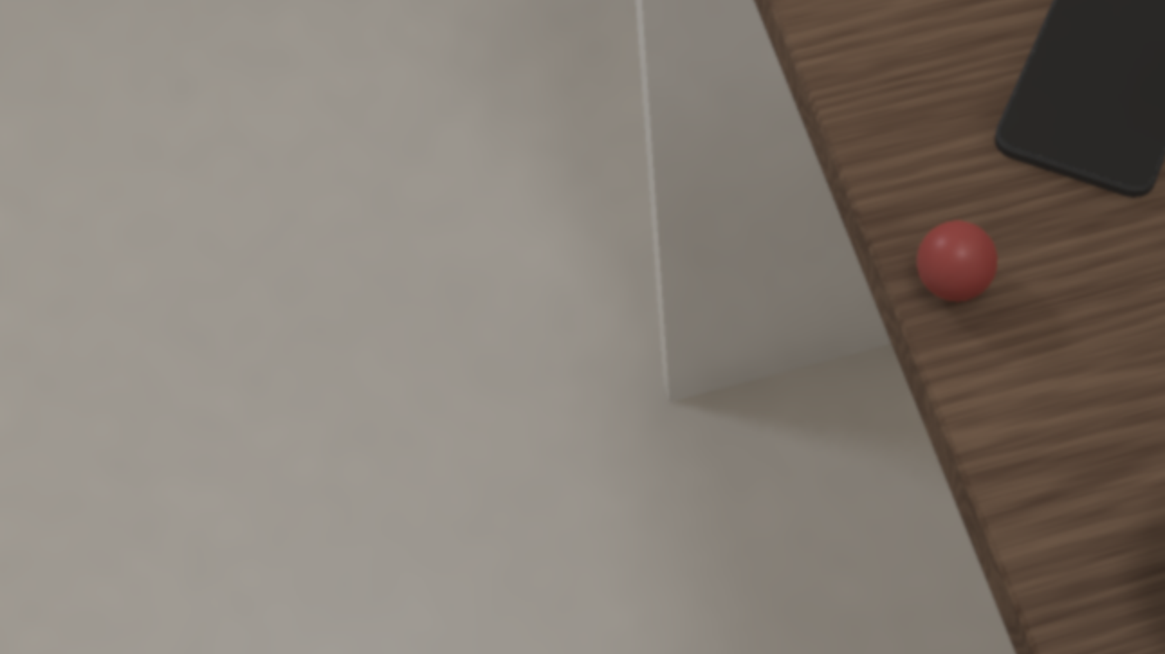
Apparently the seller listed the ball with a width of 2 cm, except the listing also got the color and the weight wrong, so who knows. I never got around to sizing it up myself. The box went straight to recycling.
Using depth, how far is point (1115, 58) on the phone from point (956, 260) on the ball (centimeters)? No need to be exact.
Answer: 16
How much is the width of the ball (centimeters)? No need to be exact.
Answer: 3
